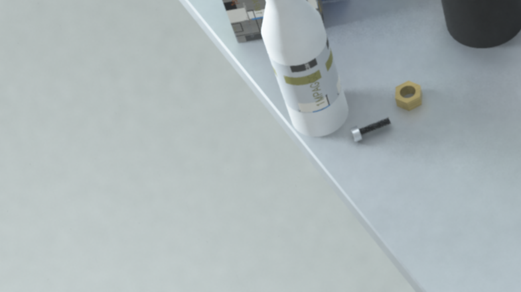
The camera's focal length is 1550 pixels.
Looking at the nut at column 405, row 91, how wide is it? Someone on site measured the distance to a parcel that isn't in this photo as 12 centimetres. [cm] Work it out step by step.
Distance ≈ 157.6 cm
Edges: (395, 96), (421, 96)
Span in pixels = 421 − 395 = 26 px
Actual span = distance × span in pixels ÷ focal length = 157.6 × 26 ÷ 1550 = 2.6 cm
